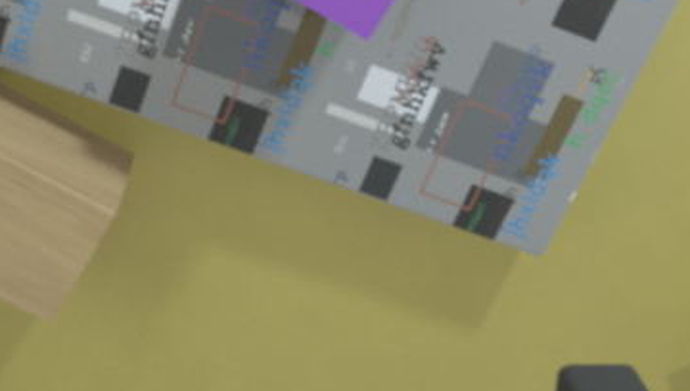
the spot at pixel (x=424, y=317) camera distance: 39.3 cm
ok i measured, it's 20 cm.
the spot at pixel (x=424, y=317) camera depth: 20 cm
